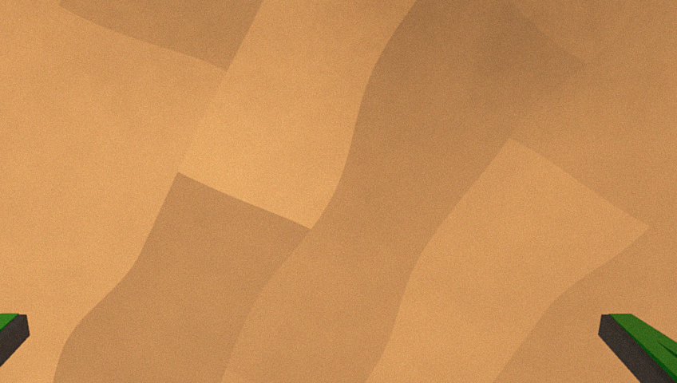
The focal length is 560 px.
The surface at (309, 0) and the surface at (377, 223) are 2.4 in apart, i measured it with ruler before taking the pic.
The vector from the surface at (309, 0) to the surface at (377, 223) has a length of 2.4 in.
